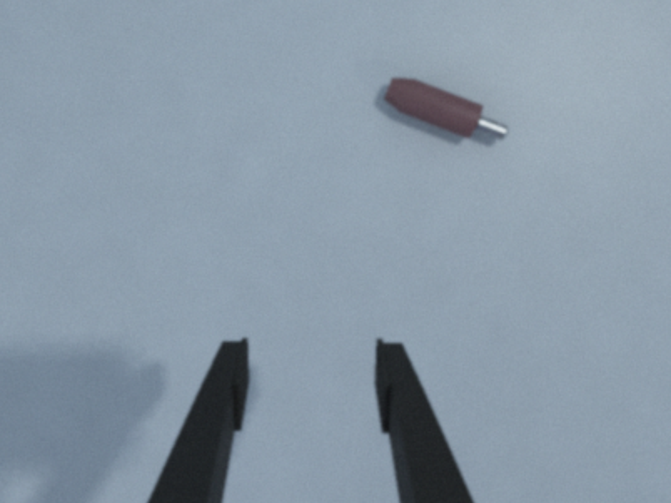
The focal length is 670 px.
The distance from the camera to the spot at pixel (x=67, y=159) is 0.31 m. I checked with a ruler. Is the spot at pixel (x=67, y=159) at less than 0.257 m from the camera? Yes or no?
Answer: No
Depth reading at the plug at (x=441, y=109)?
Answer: 0.294 m
